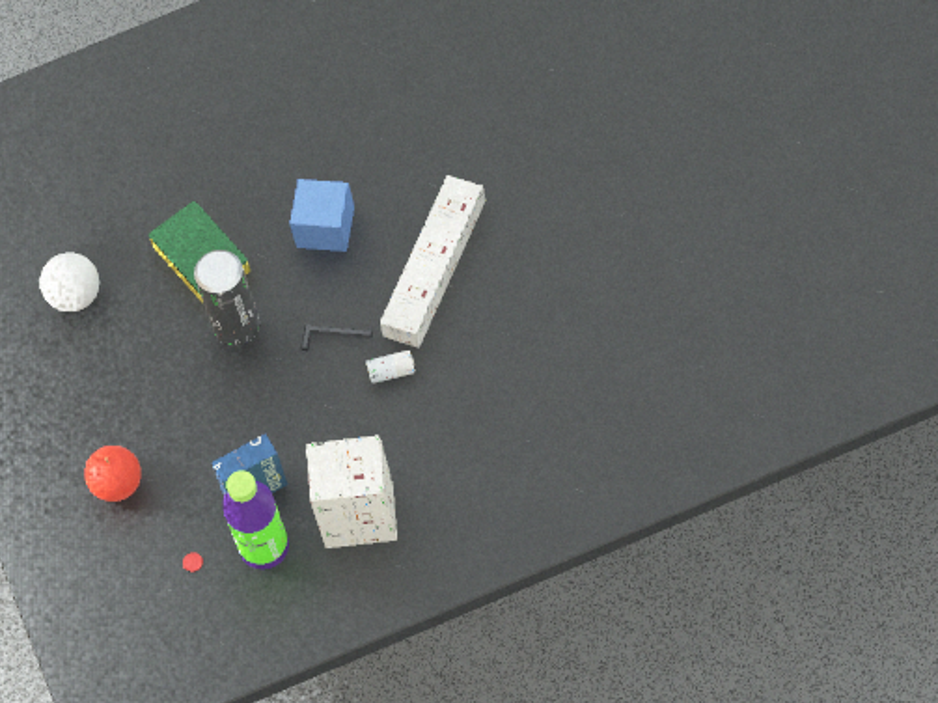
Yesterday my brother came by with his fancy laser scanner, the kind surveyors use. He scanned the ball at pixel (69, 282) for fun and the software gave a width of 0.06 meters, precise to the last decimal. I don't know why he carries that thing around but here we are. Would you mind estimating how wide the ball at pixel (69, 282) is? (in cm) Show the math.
True size = 6.0 cm (your figure)
No estimate is needed, so the answer is 6.0 cm.
